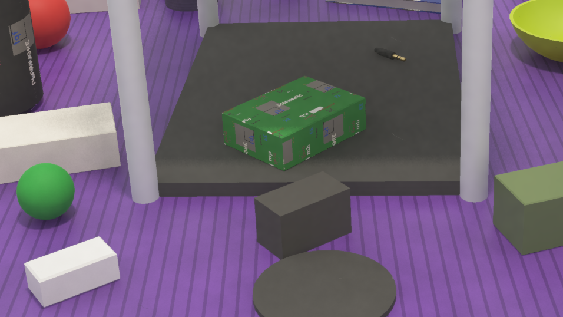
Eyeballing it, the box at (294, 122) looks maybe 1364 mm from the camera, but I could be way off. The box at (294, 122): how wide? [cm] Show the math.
Depth: about 84.1 cm
Endpoints: (236, 149), (357, 95)
Size in pixels = sqrt((357 - 236)^2 + (149 - 95)^2) = 133 px
Focal length: about 1100 px
Real size = depth * size in pixels / focal length = 84.1 * 133 / 1100 = 10.2 cm
